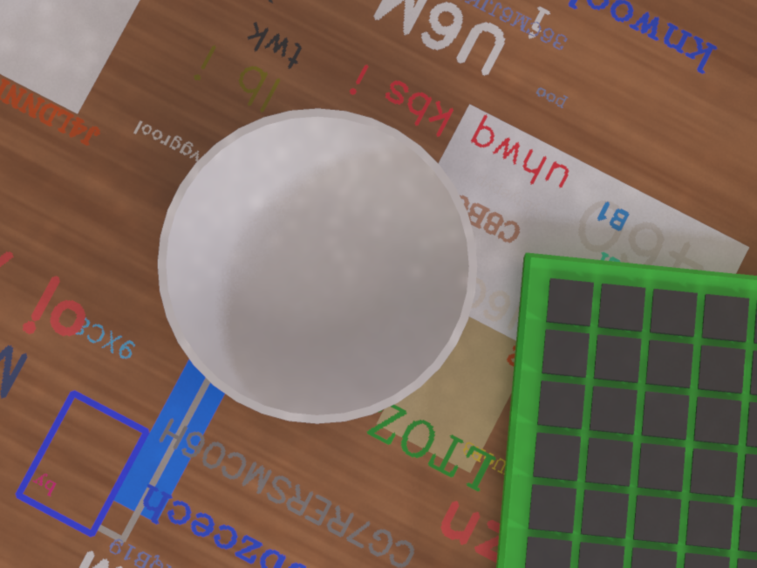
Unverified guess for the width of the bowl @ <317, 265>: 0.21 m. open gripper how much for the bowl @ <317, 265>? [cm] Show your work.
Distance from the camera ≈ 130.5 cm
Opposite edges: (206, 154), (428, 377)
Apparent span = √((428 − 206)² + (377 − 154)²) = 315 px
Focal length ≈ 3610 px
Actual span = distance from the camera × apparent span / focal length = 130.5 × 315 / 3610 = 11.4 cm
